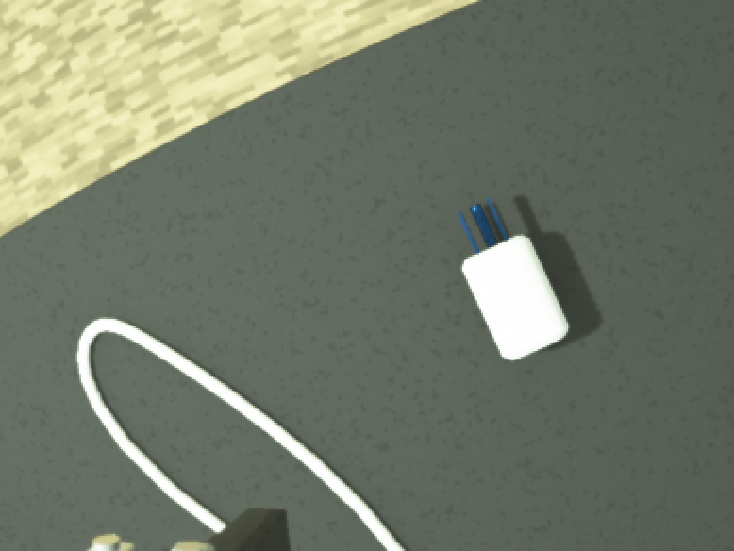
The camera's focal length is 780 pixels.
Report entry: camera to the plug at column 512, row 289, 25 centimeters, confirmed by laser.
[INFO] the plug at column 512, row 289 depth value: 25 centimeters
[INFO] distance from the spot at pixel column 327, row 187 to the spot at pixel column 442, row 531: 14 centimeters
